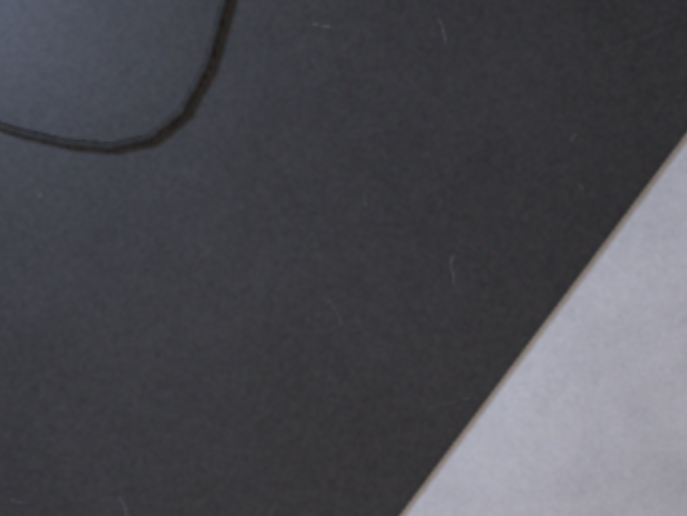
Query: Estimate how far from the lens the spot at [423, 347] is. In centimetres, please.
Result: 27.8 centimetres
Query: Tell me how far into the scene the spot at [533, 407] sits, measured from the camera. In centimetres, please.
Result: 28.5 centimetres
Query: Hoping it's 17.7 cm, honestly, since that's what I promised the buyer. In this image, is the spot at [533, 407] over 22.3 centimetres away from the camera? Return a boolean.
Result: true
